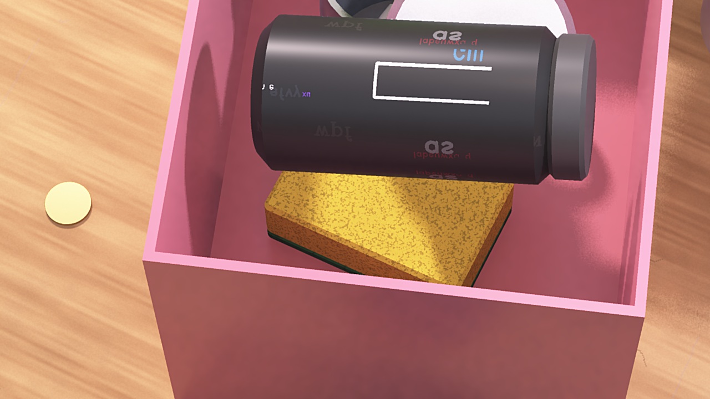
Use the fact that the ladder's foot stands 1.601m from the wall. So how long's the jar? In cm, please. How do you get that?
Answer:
Depth ≈ 103.8 cm
Endpoints: (250, 90), (594, 108)
Size in the image = √((594 - 250)² + (108 - 90)²) = 344 px
Focal length ≈ 2530 px
Real size = depth · size in the image / focal length = 103.8 · 344 / 2530 = 14.1 cm
